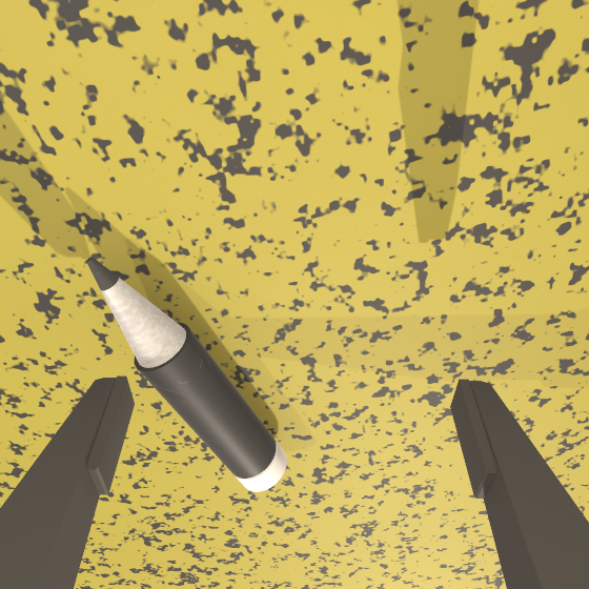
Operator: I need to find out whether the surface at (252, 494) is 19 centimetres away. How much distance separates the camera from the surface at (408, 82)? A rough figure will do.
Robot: 11 centimetres.
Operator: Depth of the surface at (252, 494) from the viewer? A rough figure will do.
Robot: 20 centimetres.
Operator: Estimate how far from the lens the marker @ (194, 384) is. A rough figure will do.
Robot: 14 centimetres.
